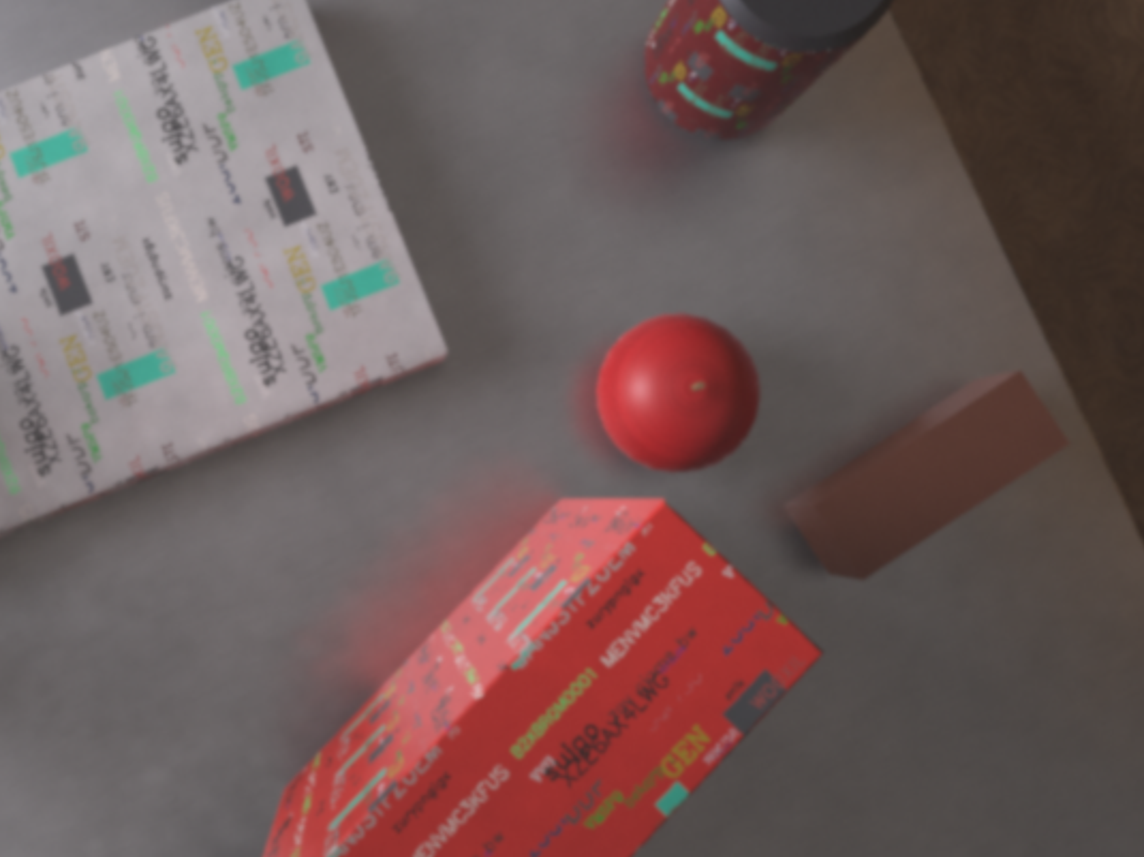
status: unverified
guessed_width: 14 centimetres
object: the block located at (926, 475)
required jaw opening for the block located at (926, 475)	3.9 centimetres
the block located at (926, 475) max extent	10.4 centimetres
